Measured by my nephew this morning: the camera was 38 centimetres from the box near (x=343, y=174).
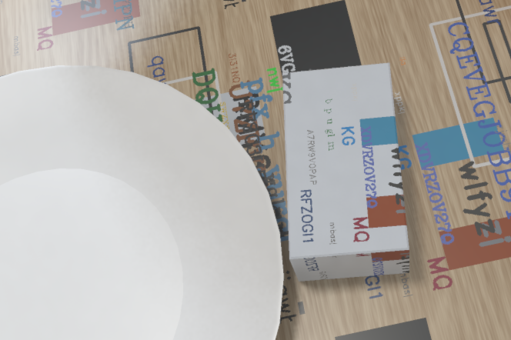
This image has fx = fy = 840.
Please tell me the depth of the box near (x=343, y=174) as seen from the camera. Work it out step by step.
Depth = 38.0 cm (as stated)
No estimate is needed, so the answer is 38.0 cm.
